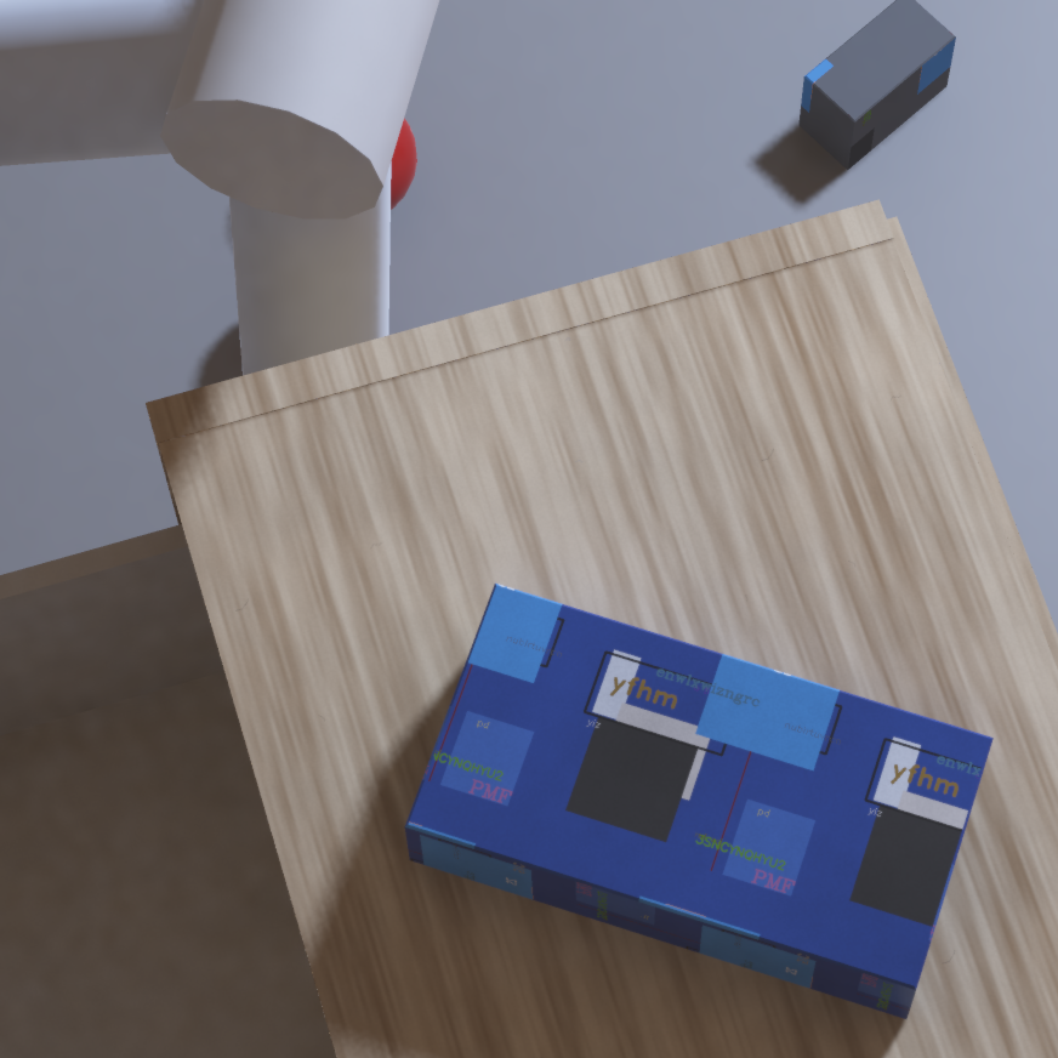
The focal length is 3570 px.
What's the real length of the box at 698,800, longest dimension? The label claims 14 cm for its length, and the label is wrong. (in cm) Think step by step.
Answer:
Depth ≈ 102.8 cm
Opposite edges: (444, 721), (949, 878)
Size in the image = sqrt((949 - 444)^2 + (878 - 721)^2) = 529 px
Real size = depth * size in the image / focal length = 102.8 * 529 / 3570 = 15.2 cm
